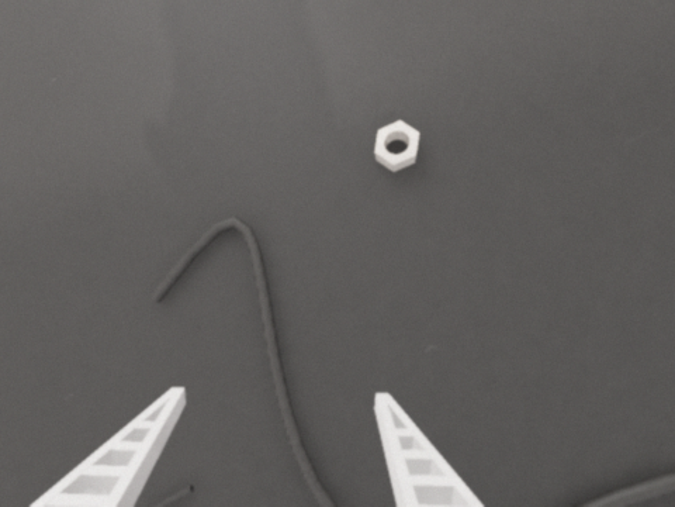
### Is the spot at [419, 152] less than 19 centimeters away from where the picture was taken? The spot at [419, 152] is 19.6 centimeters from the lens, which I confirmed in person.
no

